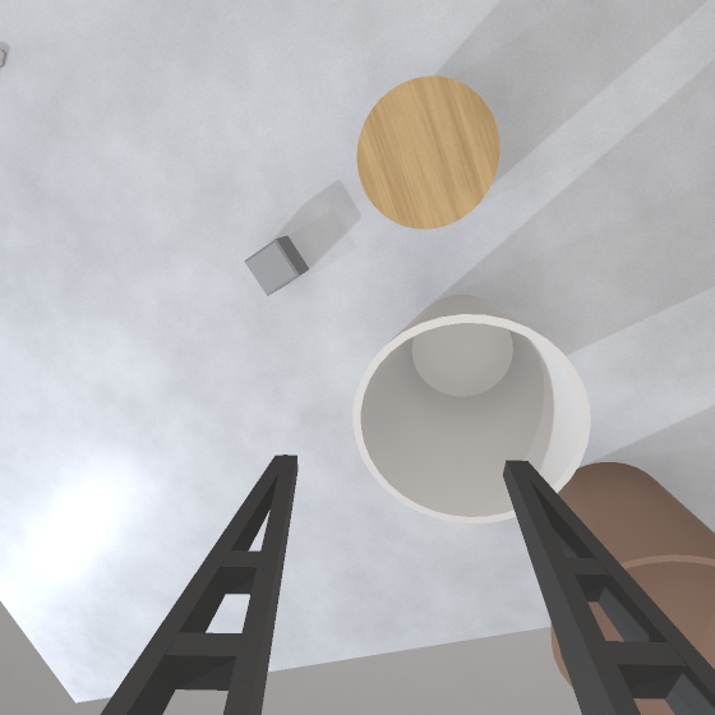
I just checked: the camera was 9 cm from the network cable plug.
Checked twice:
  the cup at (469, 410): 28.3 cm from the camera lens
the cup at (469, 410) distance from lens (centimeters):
28.3
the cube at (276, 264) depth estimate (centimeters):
27.2
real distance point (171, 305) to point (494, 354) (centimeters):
20.9
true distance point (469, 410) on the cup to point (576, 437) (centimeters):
9.3
